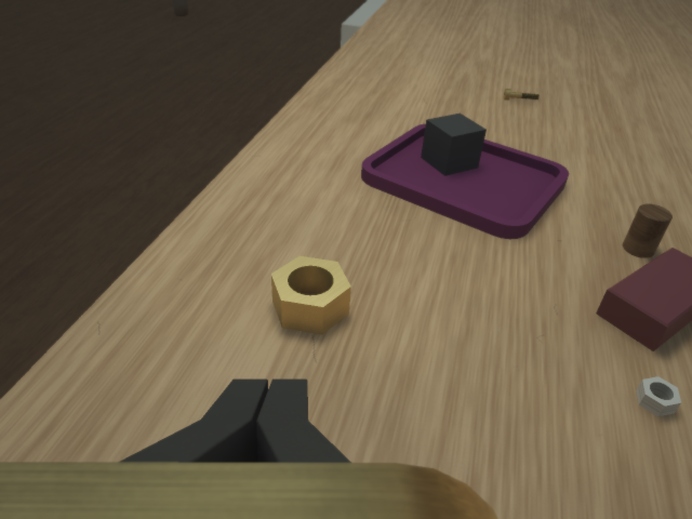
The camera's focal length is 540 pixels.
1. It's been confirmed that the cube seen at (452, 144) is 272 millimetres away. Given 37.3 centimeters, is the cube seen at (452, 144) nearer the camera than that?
yes
